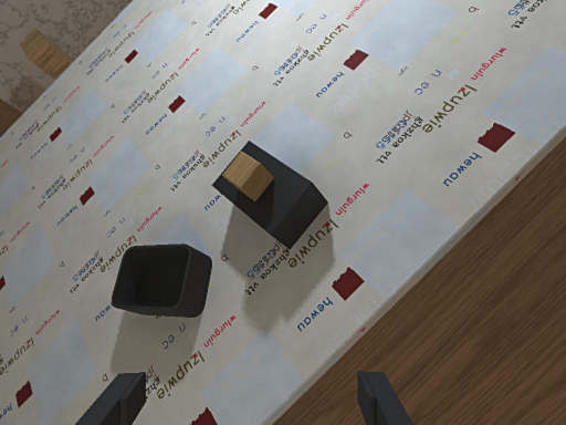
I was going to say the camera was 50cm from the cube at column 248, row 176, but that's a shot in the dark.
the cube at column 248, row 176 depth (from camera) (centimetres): 48
